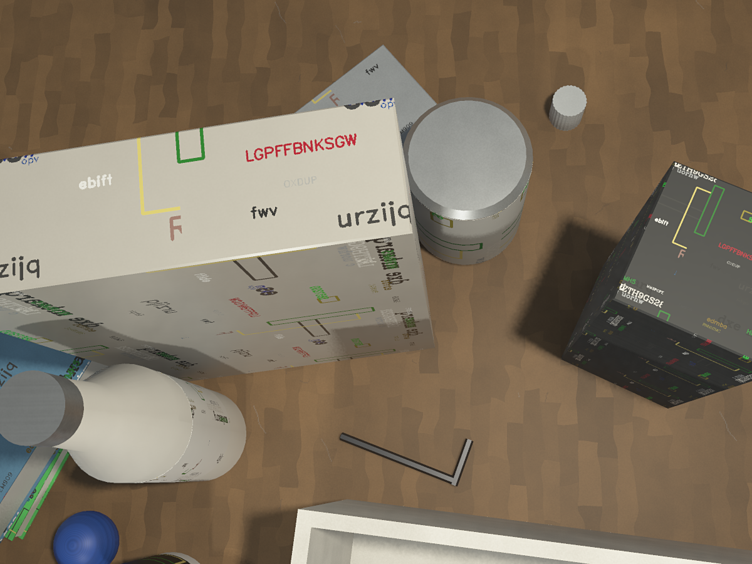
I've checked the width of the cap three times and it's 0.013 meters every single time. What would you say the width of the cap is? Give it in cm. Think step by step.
Actual size ≈ 1.3 cm (as stated)
No estimate is needed, so the answer is 1.3 cm.
